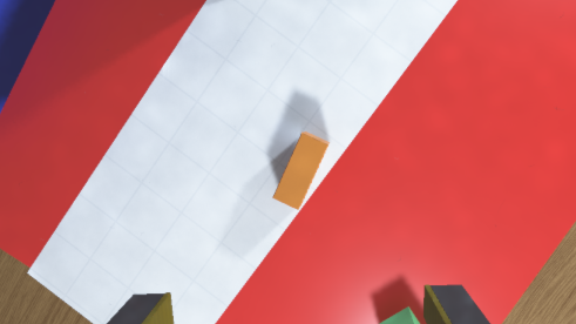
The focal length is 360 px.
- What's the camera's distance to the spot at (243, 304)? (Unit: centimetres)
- It's about 41 cm away.
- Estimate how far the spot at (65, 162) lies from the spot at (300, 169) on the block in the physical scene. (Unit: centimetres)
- Straight line: 27.7 cm.
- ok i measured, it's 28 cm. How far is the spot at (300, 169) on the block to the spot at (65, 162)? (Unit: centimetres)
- It's 28 cm.
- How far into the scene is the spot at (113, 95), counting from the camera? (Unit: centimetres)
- 41.3 cm from the camera.
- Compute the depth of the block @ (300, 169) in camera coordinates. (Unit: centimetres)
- 34.7 cm.
